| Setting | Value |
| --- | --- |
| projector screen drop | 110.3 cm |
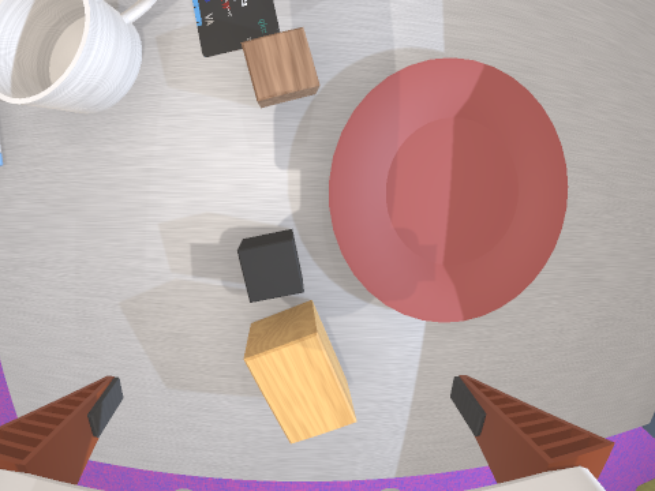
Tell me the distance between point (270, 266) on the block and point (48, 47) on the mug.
That's roughly 22.6 cm.
